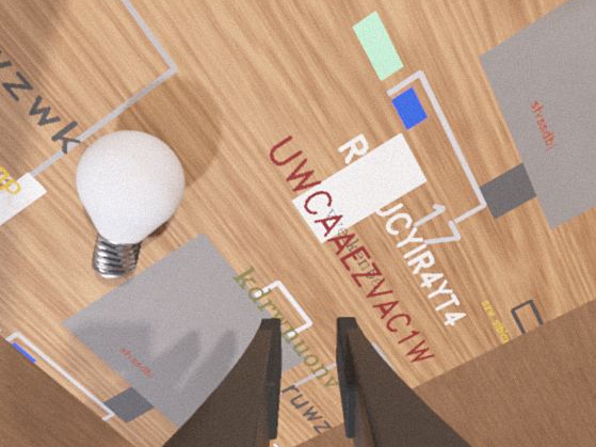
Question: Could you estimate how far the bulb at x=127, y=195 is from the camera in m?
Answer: 0.215 metres

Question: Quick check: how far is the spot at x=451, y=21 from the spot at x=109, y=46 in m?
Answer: 0.194 metres

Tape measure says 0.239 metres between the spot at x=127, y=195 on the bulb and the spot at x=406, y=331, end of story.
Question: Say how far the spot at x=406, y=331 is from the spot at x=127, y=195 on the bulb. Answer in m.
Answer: 0.239 metres

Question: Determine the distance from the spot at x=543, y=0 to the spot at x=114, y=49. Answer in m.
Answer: 0.258 metres

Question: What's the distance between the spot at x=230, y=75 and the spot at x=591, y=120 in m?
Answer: 0.24 metres

